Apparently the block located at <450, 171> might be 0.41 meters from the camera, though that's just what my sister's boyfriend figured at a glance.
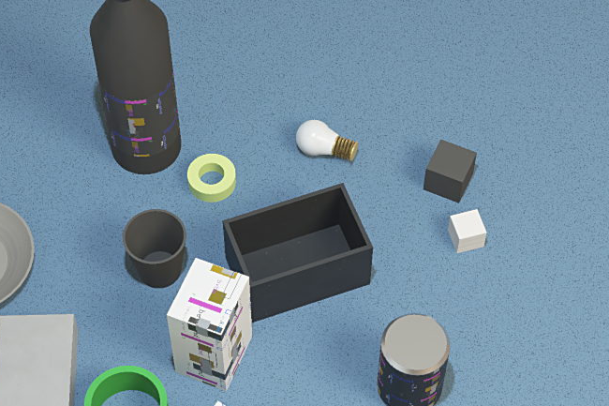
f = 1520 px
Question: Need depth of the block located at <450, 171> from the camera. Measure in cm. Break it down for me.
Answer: Real size ≈ 5.2 cm
Edges: (429, 163), (470, 178)
Size in the image = √((470 − 429)² + (178 − 163)²) = 44 px
Distance from the camera = focal length × real size / size in the image = 1520 × 5.2 / 44 = 179.6 cm
